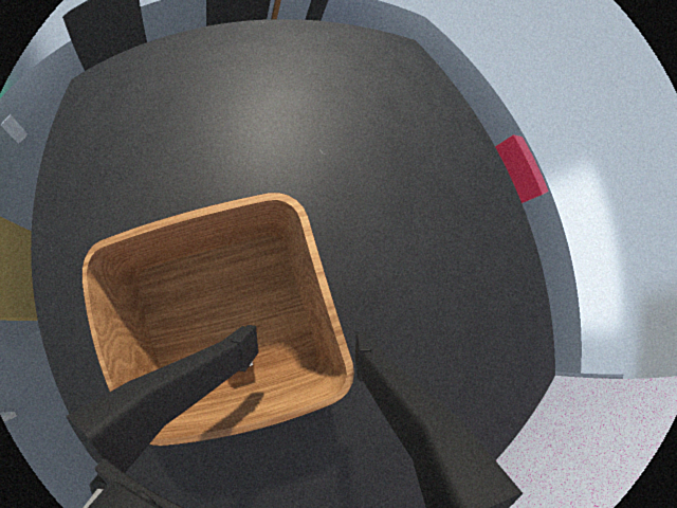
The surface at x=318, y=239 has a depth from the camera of 24.3 centimeters.
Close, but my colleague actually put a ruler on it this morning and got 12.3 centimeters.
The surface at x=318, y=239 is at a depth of 12.3 centimeters.
